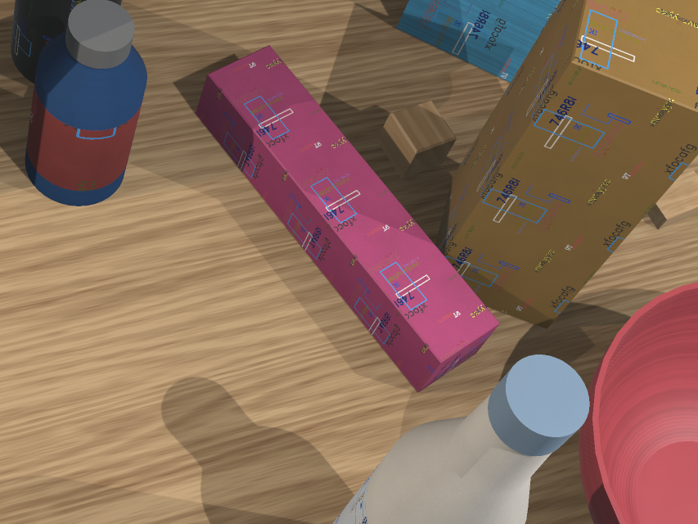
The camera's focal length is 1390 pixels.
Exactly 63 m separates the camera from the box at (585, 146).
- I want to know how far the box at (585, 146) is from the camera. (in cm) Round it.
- Roughly 63 centimeters. The 63 m figure must have the wrong number or unit.
